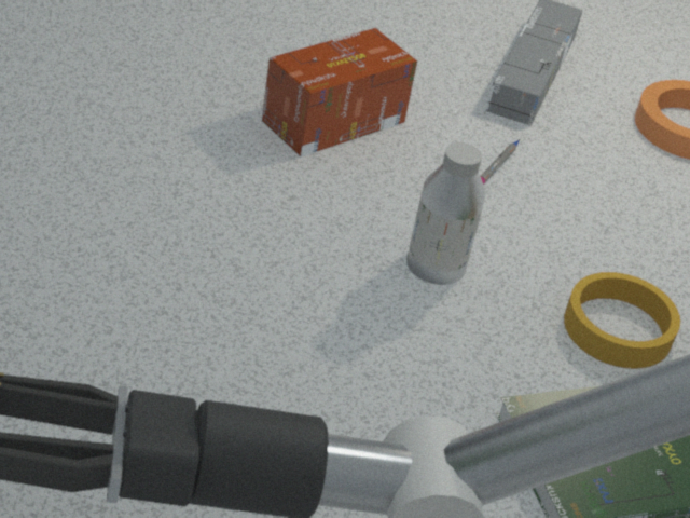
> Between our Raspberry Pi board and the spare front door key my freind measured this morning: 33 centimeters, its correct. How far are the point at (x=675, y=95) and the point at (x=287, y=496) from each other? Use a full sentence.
The segment joining the point at (x=675, y=95) and the point at (x=287, y=496) has a length of 79.4 centimeters.
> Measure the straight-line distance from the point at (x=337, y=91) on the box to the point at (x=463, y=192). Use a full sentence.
The 3D distance between the point at (x=337, y=91) on the box and the point at (x=463, y=192) comes to 19.9 centimeters.
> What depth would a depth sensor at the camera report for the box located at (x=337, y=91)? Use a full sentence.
Along the camera's viewing axis, the box located at (x=337, y=91) is 121.5 centimeters out.
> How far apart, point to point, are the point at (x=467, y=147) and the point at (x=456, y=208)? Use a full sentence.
From the point at (x=467, y=147) to the point at (x=456, y=208) it is 5.1 centimeters.
